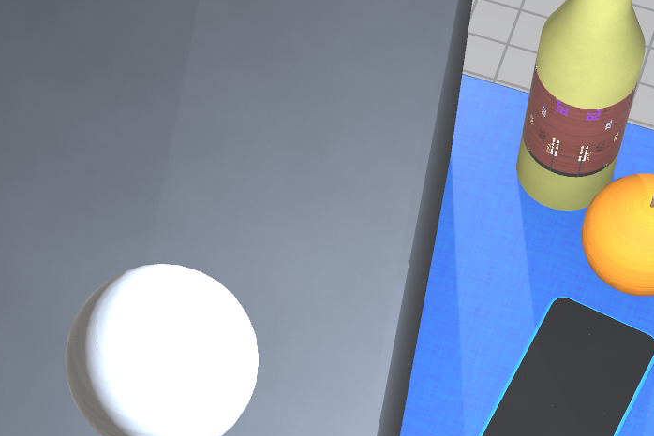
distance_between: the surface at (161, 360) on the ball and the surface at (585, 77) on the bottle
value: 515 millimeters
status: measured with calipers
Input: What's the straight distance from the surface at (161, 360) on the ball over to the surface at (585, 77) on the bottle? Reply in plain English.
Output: No need to estimate: it's 515 millimeters.
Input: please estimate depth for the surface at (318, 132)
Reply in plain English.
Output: The camera is 902 millimeters from the surface at (318, 132).
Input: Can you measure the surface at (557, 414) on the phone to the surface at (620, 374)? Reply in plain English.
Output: I get 45 millimeters.
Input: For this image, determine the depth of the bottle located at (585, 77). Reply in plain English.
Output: It's 1234 millimeters away.
